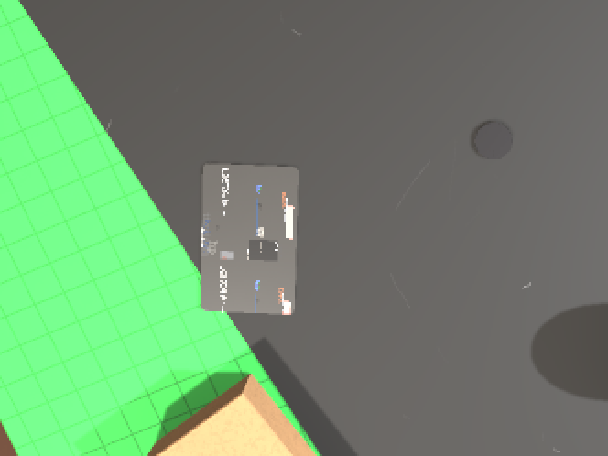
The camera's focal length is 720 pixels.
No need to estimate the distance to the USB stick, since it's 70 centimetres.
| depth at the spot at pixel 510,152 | 40 centimetres. |
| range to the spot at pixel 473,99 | 39 centimetres. |
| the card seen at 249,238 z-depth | 42 centimetres. |
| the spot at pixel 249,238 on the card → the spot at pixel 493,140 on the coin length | 15 centimetres. |
